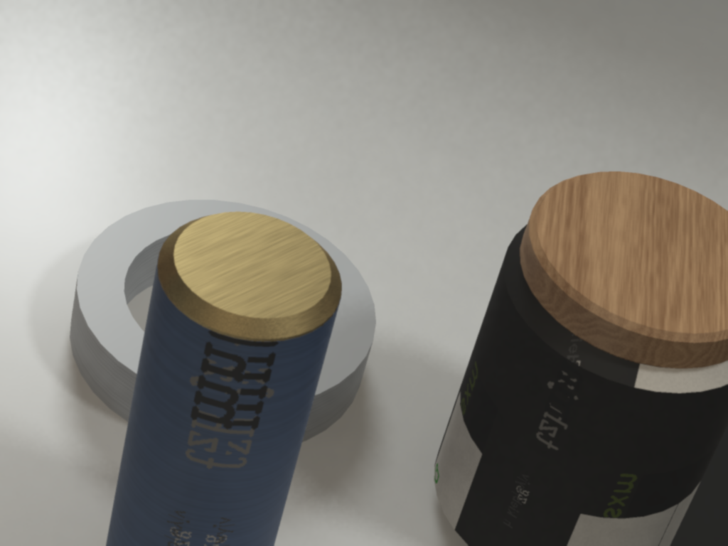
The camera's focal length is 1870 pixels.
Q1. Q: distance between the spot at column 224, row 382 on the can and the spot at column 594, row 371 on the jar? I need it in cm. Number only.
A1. 12

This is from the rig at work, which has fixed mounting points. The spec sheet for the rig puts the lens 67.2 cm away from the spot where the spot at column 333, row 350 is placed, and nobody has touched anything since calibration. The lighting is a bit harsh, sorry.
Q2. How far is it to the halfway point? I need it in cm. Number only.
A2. 33.6

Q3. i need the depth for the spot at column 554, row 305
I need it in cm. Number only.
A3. 57.4

